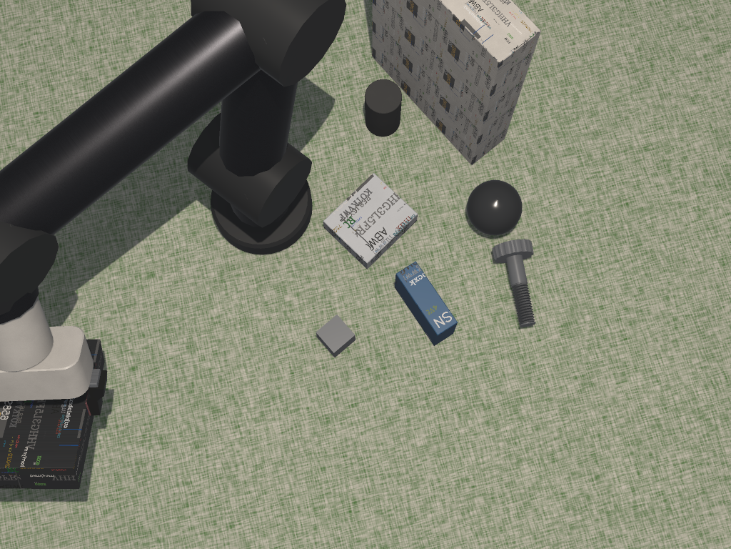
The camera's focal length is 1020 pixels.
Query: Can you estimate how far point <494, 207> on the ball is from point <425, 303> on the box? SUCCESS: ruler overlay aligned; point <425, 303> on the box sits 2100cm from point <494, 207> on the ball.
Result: About 14.3cm, going by the photo. Is 2100cm a typo?
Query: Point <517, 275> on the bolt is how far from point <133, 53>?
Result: 57.1cm
